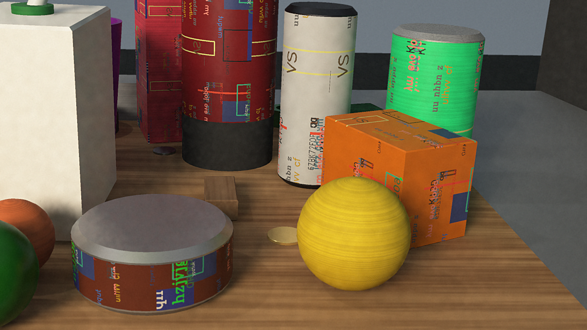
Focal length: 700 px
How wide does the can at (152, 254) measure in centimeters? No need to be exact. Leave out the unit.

8

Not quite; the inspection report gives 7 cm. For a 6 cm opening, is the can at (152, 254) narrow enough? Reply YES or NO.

NO.

